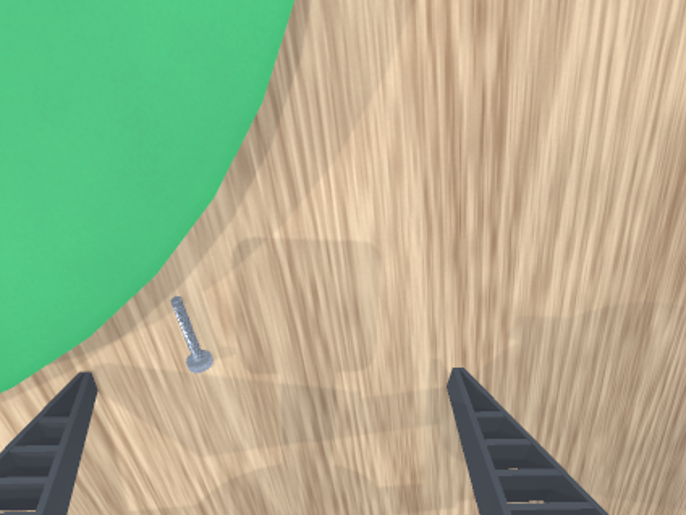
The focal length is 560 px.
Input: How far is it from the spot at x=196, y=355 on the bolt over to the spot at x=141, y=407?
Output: about 2.6cm
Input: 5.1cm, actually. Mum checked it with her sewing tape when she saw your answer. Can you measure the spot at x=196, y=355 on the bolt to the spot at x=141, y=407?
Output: 5.1cm
